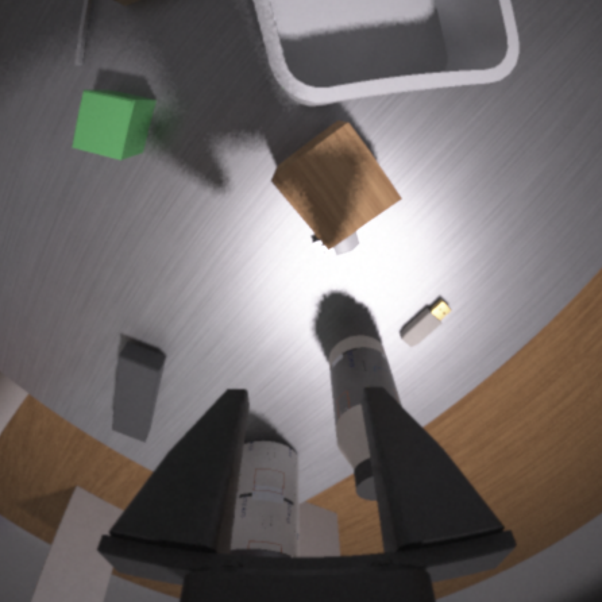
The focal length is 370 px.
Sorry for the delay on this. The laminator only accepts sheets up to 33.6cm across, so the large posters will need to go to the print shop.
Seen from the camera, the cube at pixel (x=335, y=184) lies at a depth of 17.5cm.
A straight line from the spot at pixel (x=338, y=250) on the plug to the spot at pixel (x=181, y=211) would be 10.6cm long.
